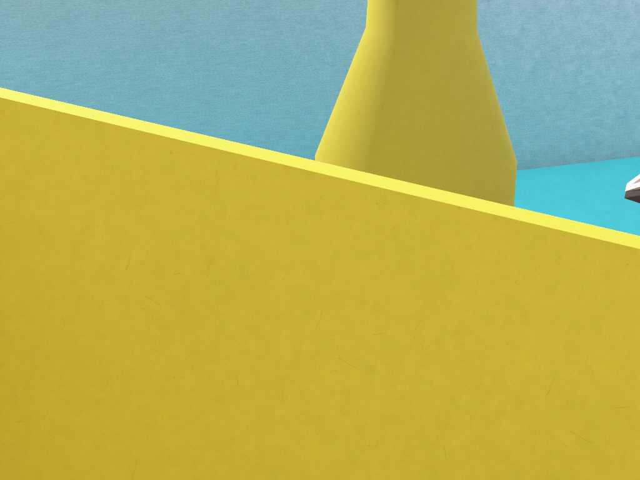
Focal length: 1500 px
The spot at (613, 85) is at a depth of 308 cm.
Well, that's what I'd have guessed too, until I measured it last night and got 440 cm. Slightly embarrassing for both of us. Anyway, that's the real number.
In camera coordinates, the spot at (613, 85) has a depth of 440 cm.
